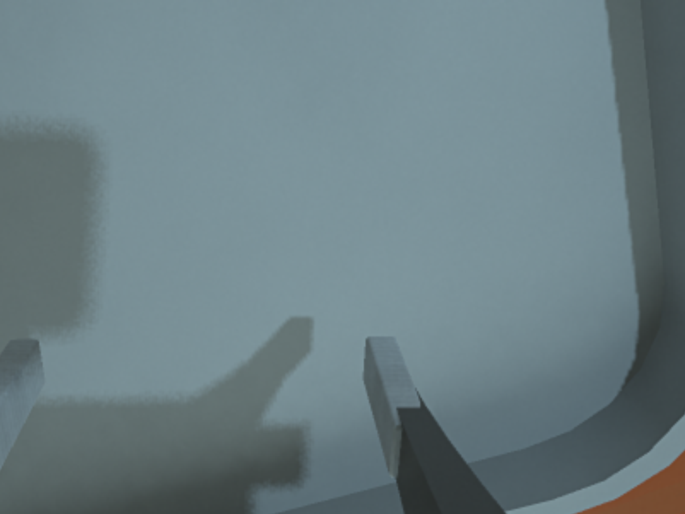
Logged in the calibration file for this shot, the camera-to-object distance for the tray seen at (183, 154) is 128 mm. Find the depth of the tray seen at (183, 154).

128 mm

